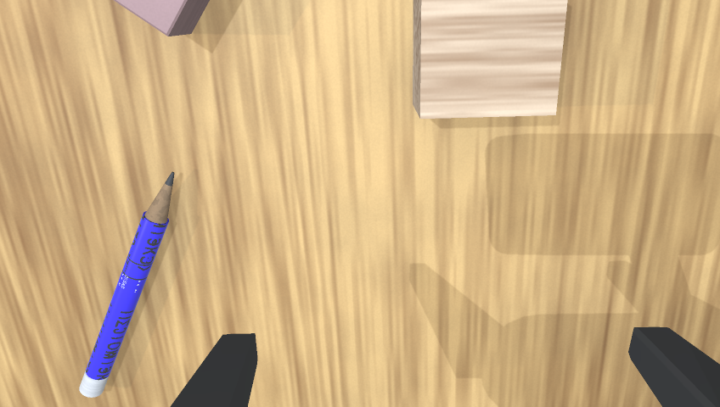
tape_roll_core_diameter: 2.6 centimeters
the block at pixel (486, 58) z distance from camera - 17.6 centimeters
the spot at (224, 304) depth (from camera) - 24.7 centimeters
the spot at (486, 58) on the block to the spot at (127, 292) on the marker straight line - 18.1 centimeters
